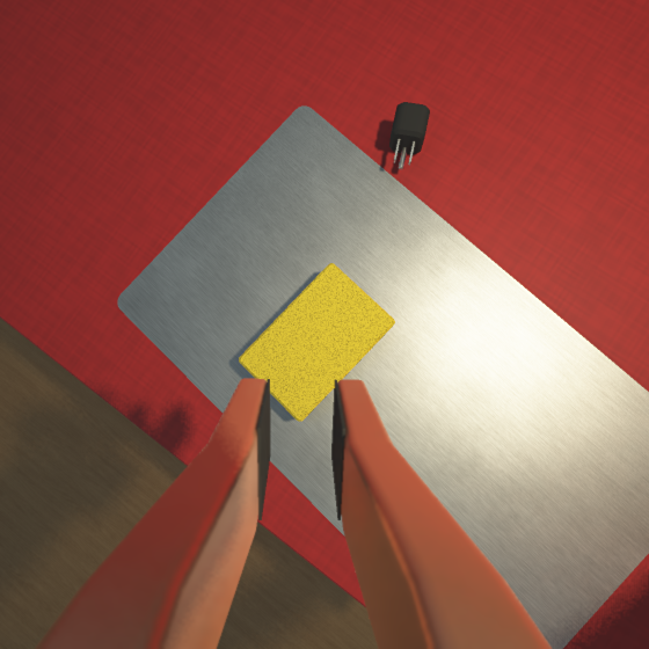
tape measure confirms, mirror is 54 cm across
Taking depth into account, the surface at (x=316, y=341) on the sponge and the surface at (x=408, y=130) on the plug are 18.8 cm apart.
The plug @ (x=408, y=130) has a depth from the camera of 33.9 cm.
